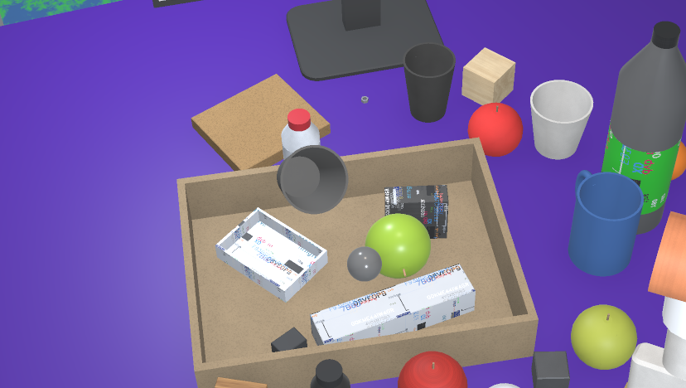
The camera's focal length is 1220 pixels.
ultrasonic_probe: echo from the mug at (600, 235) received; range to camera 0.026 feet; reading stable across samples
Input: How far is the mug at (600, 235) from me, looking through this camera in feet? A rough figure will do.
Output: I think there's been a mix-up: it looks like 5 feet, not 0.026 feet.
